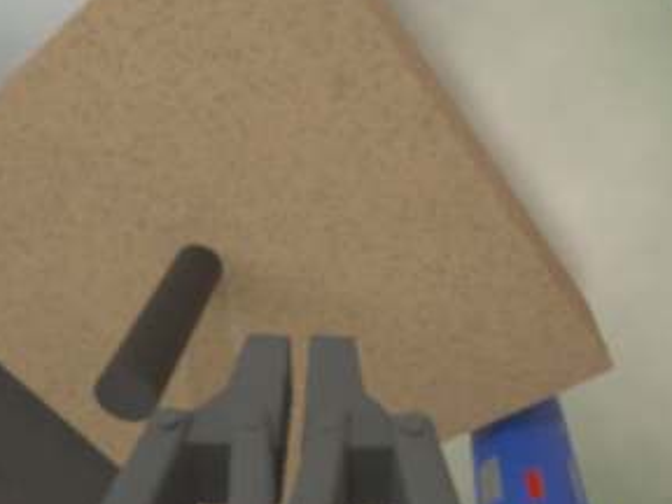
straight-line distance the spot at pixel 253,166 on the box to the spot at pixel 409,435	178 mm
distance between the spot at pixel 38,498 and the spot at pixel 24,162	304 mm
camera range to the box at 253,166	274 mm
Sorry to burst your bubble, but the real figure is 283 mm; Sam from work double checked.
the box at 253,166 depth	283 mm
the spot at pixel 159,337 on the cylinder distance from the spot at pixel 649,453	319 mm
